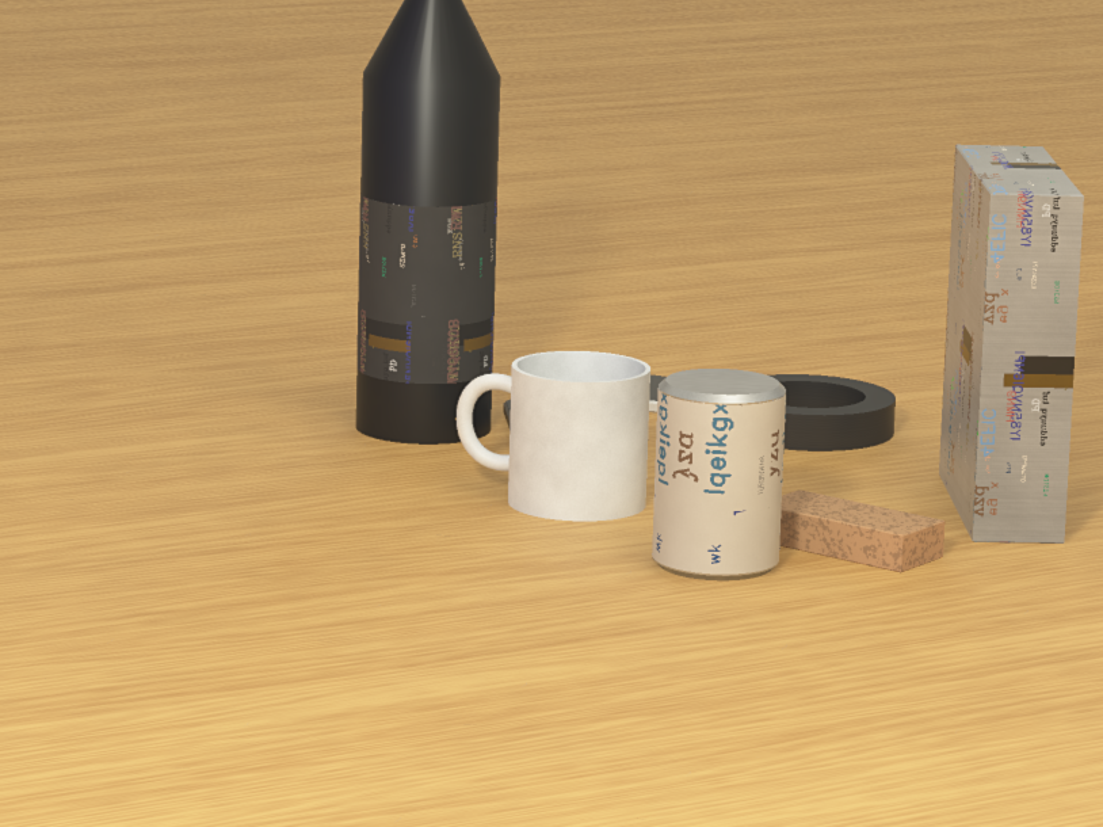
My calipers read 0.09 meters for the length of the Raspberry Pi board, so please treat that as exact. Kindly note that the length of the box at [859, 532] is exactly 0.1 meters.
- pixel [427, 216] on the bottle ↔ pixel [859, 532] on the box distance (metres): 0.4
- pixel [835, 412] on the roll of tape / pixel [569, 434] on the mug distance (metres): 0.27
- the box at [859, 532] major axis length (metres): 0.1
